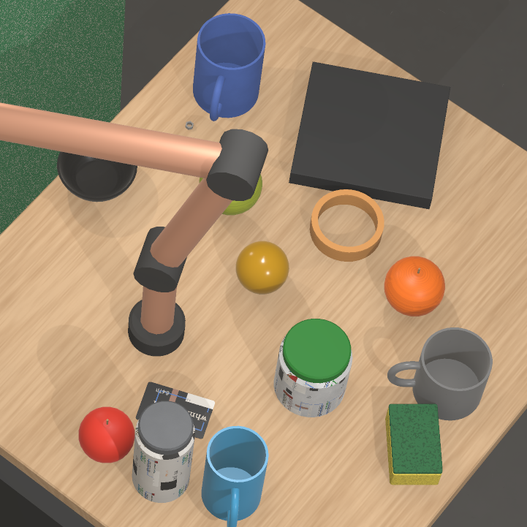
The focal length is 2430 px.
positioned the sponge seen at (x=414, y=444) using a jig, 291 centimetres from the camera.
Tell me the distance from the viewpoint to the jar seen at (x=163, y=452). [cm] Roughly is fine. 278 centimetres
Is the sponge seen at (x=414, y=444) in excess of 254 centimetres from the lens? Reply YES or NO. YES
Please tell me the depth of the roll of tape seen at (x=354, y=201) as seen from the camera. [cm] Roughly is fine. 310 centimetres
